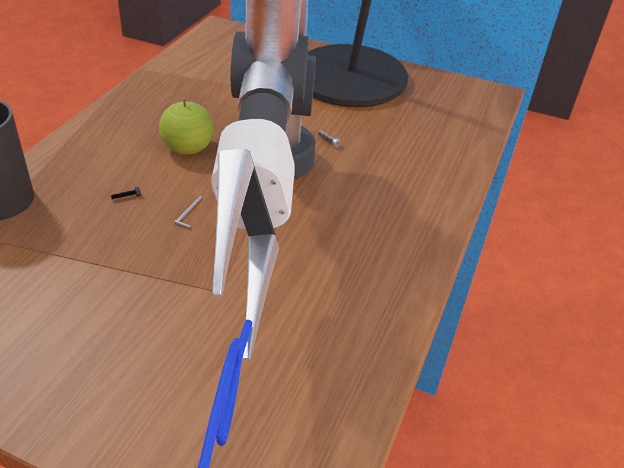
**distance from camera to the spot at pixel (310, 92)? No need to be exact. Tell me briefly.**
Approximately 71 centimeters.

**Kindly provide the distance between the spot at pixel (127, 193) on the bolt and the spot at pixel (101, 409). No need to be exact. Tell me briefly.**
The distance is about 27 centimeters.

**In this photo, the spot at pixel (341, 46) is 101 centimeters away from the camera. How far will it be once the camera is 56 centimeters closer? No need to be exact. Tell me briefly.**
That would be 45 centimeters.

